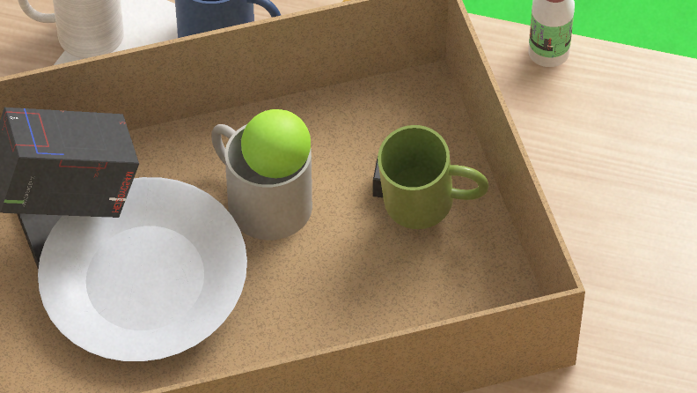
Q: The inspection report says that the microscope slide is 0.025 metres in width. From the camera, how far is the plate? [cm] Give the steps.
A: Physical size ≈ 20.1 cm
Endpoints: (51, 320), (236, 224)
Size in pixels = √((236 - 51)² + (320 - 224)²) = 208 px
Focal length ≈ 2510 px
Distance from the camera = focal length · physical size / size in pixels = 2510 · 20.1 / 208 = 242.6 cm
